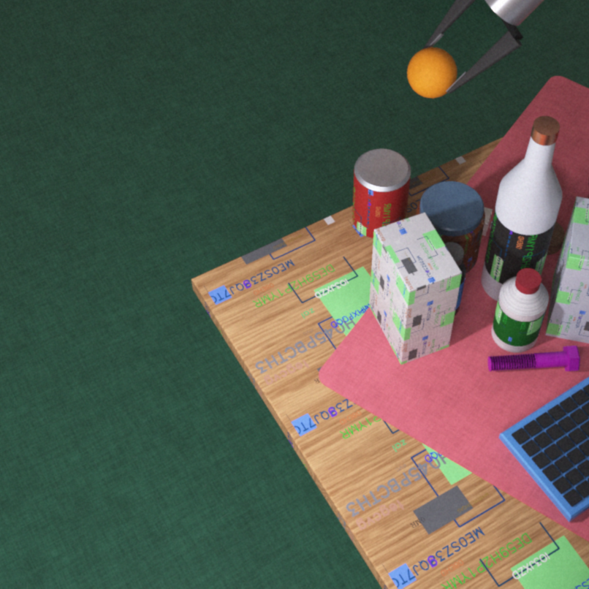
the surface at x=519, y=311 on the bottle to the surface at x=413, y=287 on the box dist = 0.16 metres
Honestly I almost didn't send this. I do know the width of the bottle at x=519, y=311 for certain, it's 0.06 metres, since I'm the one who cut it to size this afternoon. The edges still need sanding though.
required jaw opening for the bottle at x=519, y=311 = 0.06 metres
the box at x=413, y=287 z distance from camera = 1.31 metres
